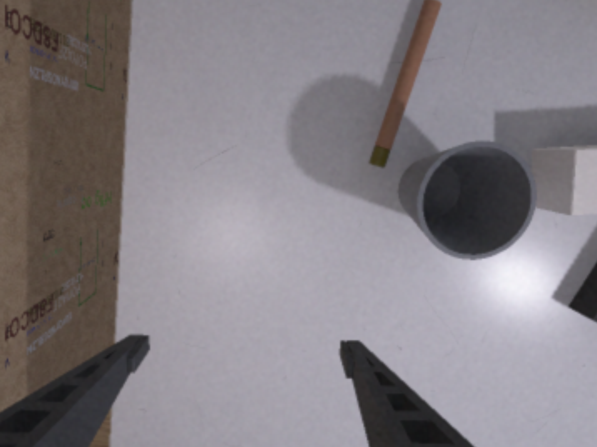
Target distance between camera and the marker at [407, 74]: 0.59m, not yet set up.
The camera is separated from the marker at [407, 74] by 0.295m.
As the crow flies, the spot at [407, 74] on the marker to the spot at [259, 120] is 0.106m.
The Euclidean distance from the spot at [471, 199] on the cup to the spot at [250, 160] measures 0.157m.
